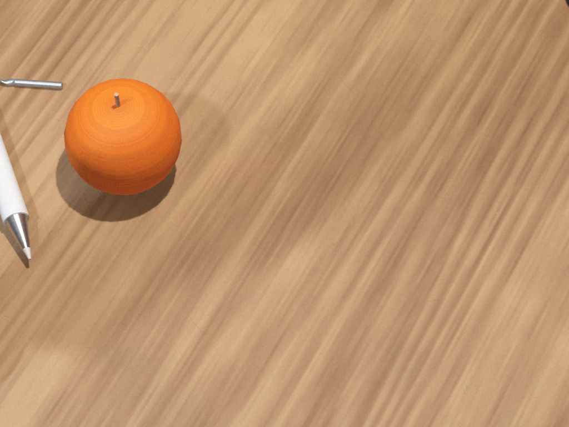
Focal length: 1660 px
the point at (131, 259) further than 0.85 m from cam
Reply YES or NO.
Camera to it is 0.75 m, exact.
NO

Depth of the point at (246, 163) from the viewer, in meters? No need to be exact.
0.78 m

